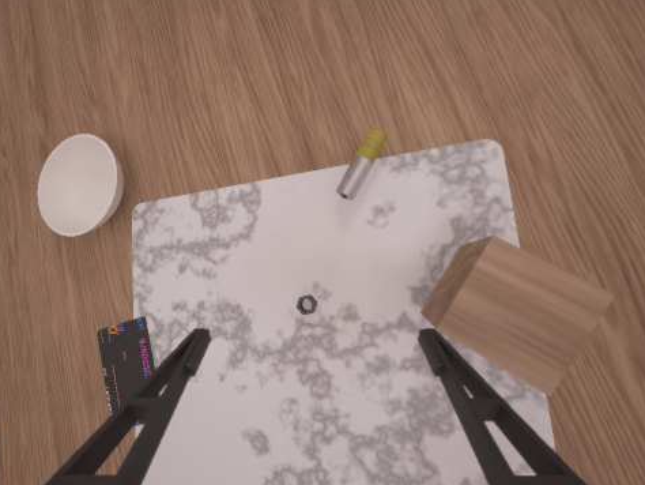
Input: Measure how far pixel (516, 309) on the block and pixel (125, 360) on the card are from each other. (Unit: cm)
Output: Straight line: 28.5 cm.
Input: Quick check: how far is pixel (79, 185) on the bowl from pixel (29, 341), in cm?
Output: Around 16.3 cm.
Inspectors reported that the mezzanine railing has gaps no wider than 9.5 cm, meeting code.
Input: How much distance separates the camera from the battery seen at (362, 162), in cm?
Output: Its depth is about 18.3 cm.
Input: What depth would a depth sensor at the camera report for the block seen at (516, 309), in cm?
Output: 12.3 cm, roughly.
